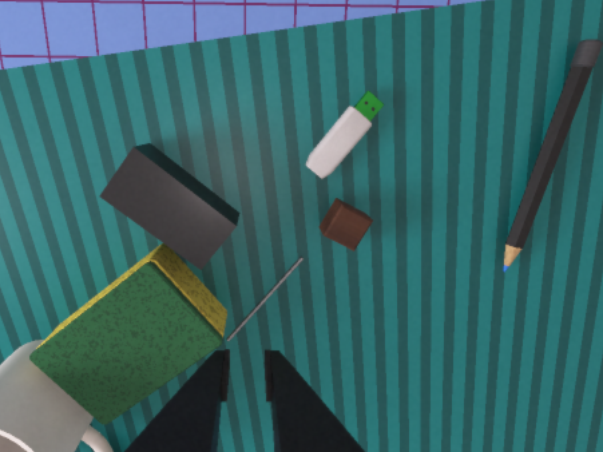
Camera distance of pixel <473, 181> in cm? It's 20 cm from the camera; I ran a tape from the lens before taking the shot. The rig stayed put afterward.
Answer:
20cm
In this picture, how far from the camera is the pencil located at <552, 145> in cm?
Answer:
19.1cm
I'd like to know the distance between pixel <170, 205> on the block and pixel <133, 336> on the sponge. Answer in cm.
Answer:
6.4cm
